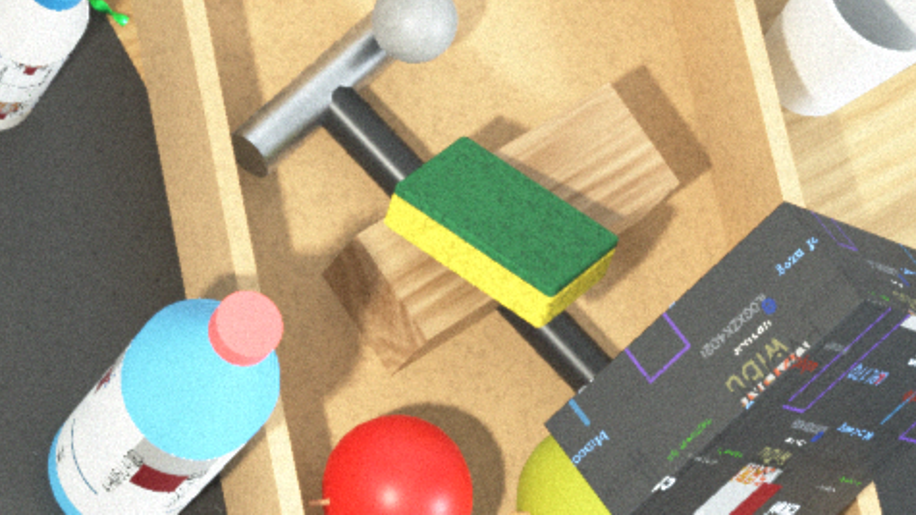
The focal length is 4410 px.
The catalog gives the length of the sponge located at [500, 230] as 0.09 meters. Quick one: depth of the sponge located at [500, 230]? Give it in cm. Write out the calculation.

Actual span = 9.0 cm, as given
Edges: (415, 172), (587, 288)
Span in the image = √((587 − 415)² + (288 − 172)²) = 207 px
Depth = focal length × actual span ÷ span in the image = 4410 × 9.0 ÷ 207 = 191.7 cm
